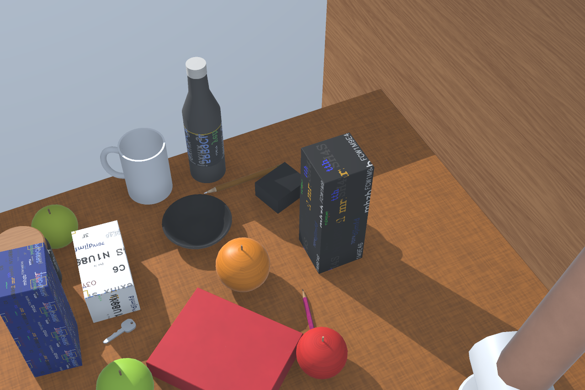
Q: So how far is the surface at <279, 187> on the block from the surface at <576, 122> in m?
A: 1.788 m.
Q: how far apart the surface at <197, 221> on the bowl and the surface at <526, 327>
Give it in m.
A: 0.562 m.
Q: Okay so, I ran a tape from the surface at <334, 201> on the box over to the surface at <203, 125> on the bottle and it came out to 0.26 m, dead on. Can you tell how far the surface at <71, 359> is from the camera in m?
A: 0.995 m.
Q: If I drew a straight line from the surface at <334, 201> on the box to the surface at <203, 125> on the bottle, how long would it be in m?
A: 0.26 m.
